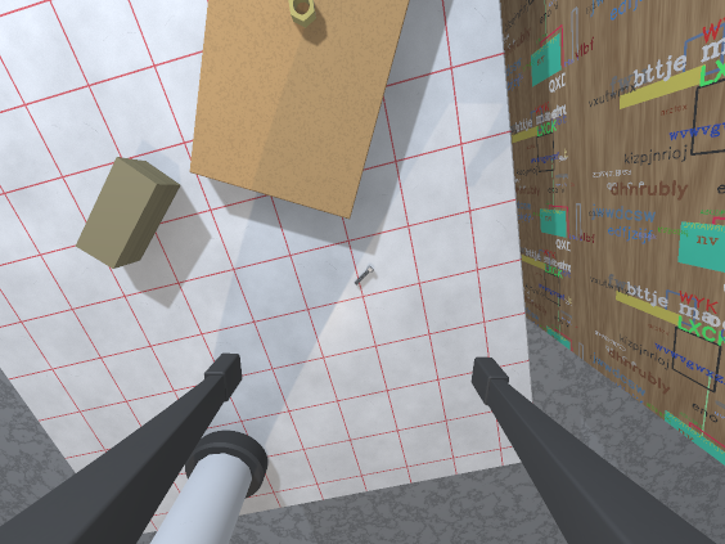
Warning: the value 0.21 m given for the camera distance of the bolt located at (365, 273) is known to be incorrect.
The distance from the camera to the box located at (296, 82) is 0.22 m.
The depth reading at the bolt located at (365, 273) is 0.28 m.
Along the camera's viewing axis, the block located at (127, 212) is 0.23 m out.
